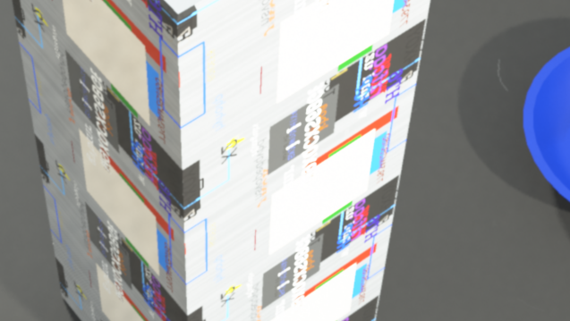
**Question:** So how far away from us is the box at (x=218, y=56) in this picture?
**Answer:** 29 cm

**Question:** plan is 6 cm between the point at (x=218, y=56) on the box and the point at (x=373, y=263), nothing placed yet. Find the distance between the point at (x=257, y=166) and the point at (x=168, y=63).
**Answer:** 5 cm

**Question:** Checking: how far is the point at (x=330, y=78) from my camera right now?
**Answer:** 33 cm

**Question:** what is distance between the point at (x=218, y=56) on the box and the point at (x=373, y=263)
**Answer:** 14 cm

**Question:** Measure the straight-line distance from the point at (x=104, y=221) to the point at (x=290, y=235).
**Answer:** 5 cm

